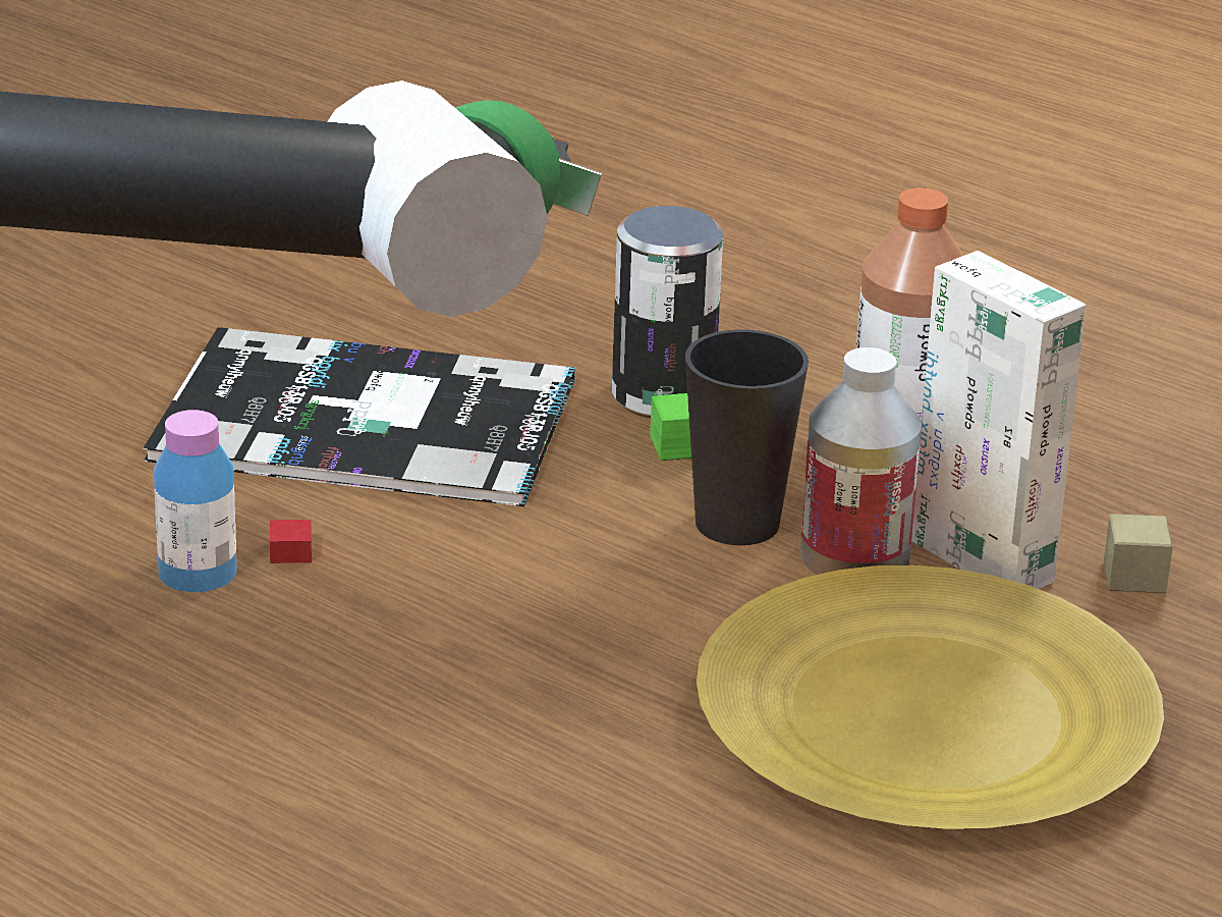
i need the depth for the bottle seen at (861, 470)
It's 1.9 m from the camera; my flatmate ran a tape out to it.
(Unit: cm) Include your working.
Depth ≈ 190.0 cm, as given
So the depth is 190.0 cm.
